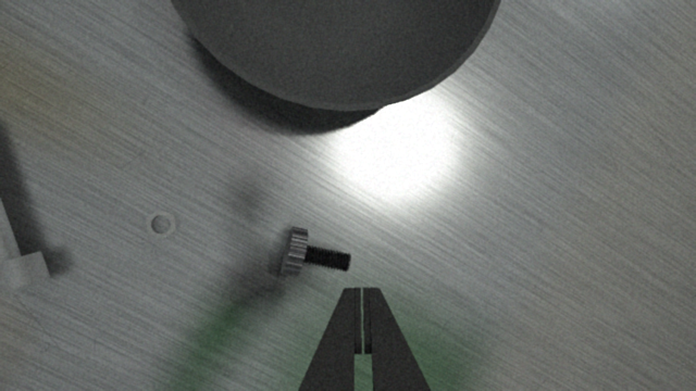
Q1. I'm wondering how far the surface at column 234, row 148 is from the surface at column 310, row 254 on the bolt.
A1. 6.7 cm

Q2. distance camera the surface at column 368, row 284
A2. 25 cm

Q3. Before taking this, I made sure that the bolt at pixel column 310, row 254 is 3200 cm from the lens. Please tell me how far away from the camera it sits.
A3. It looks closer to 22.8 cm, so I'd double-check that 3200 cm.

